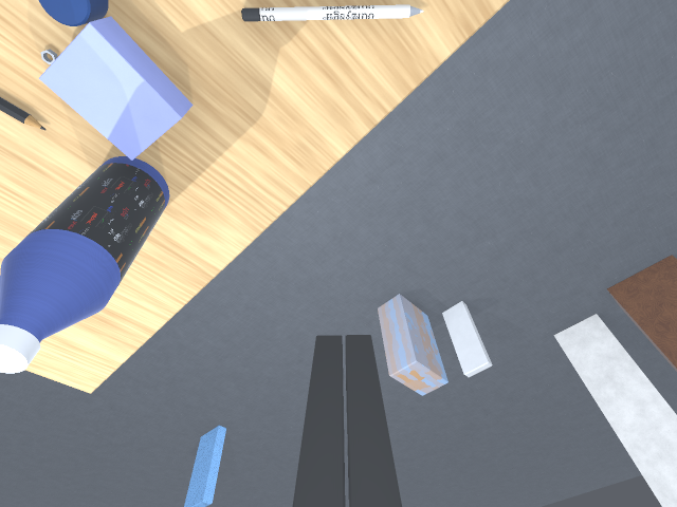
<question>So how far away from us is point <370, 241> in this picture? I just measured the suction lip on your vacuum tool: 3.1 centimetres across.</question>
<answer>approx. 149.5 centimetres</answer>
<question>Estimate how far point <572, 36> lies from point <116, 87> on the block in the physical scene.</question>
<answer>approx. 125.5 centimetres</answer>
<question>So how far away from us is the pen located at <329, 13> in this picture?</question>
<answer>approx. 28.8 centimetres</answer>
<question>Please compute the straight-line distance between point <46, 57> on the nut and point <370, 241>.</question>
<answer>approx. 125.2 centimetres</answer>
